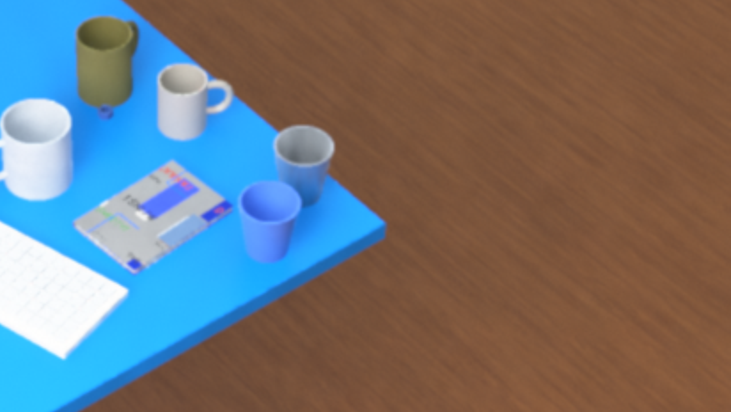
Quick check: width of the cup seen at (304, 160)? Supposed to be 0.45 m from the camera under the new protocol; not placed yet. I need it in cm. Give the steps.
Distance from the camera ≈ 251.1 cm
Opposite edges: (275, 158), (325, 172)
Size in pixels = √((325 − 275)² + (172 − 158)²) = 52 px
Focal length ≈ 1950 px
Physical size = distance from the camera × size in pixels ÷ focal length = 251.1 × 52 ÷ 1950 = 6.7 cm
